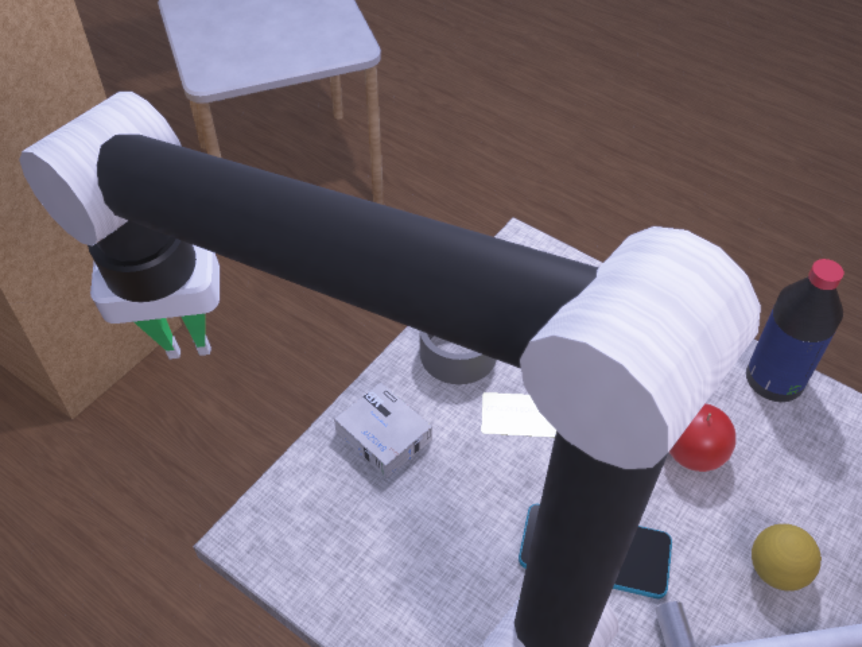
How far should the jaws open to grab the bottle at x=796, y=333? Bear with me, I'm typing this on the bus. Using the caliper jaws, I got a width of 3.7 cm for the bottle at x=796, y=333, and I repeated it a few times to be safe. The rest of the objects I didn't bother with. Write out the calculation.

Actual size = 3.7 cm (given)
No estimate is needed, so the answer is 3.7 cm.
